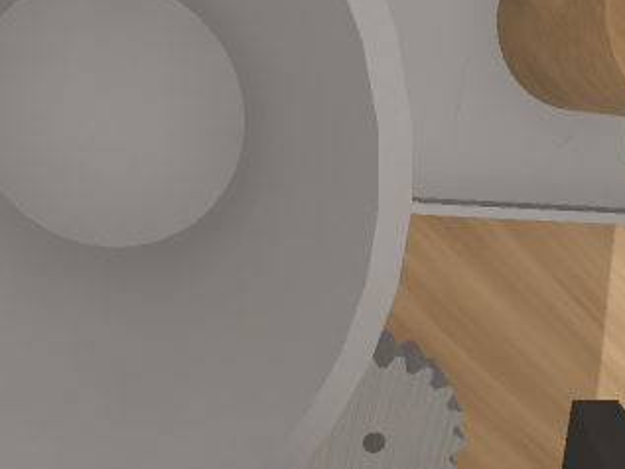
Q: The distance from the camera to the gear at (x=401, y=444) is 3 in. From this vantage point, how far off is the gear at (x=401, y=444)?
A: 3 in.
